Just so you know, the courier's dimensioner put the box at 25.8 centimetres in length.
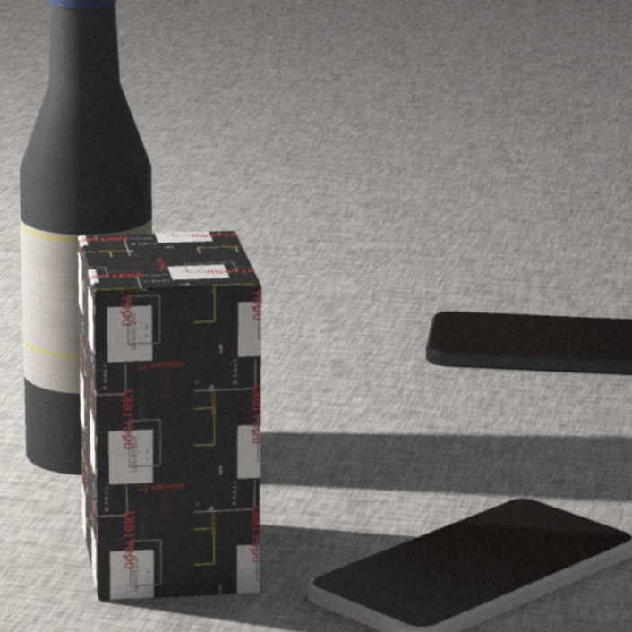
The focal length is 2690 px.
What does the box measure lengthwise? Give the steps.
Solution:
Physical span ≈ 25.8 cm (your figure)
No estimate is needed, so the answer is 25.8 cm.
